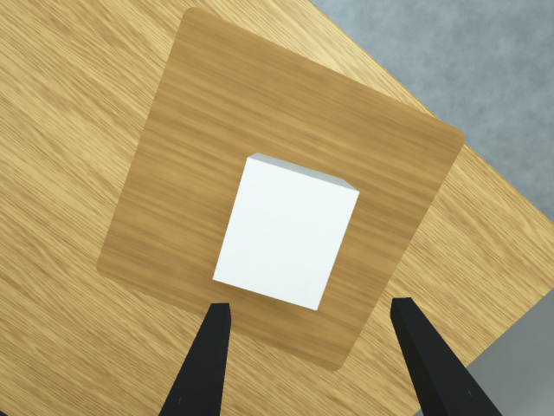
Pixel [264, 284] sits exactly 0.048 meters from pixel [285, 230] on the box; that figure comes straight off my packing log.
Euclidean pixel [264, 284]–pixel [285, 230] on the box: 0.048 meters.
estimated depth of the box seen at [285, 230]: 0.268 meters.
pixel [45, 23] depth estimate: 0.325 meters.
